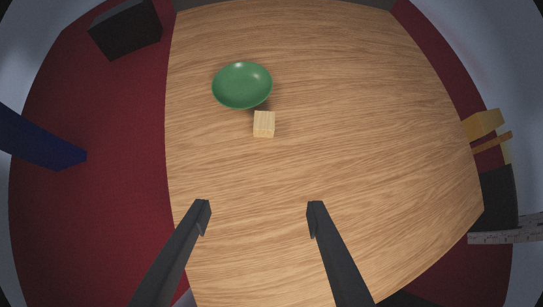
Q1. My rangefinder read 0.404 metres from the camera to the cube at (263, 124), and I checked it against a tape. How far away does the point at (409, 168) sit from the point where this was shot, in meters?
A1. 0.451

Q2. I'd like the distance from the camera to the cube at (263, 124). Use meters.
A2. 0.404

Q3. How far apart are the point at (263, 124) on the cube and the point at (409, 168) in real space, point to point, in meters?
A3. 0.439

